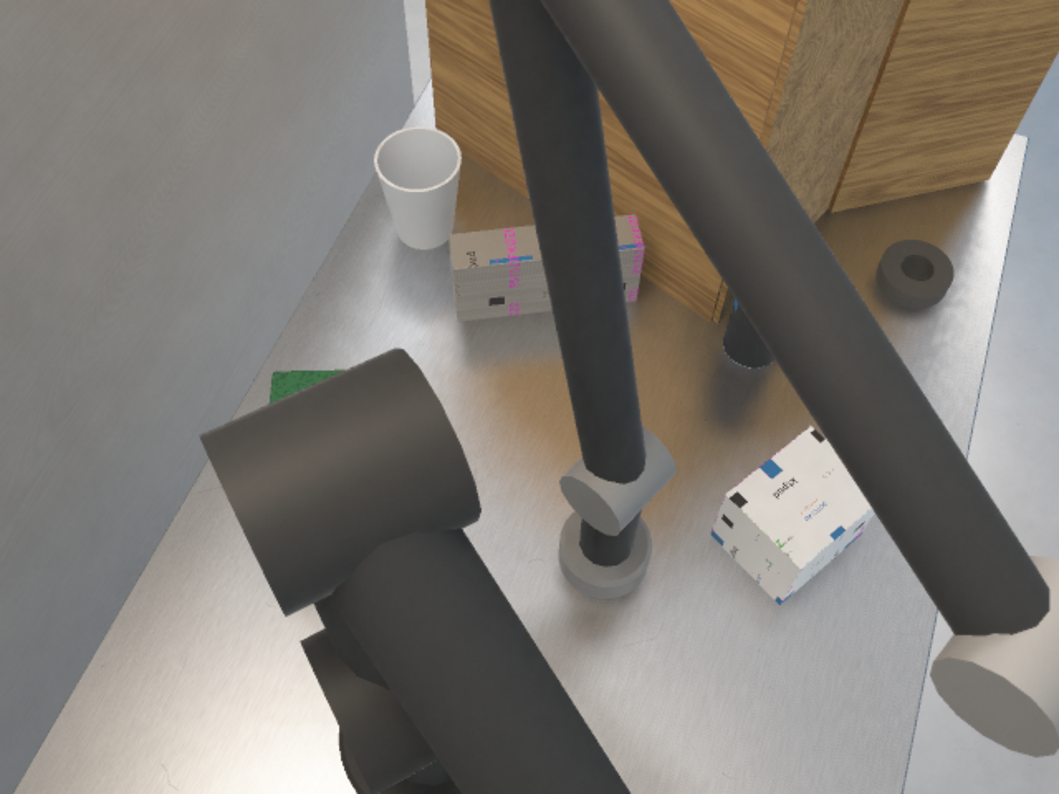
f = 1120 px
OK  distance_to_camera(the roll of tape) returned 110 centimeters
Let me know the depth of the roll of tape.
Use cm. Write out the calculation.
Distance ≈ 110.0 cm (as stated)
Answer: 110.0 cm
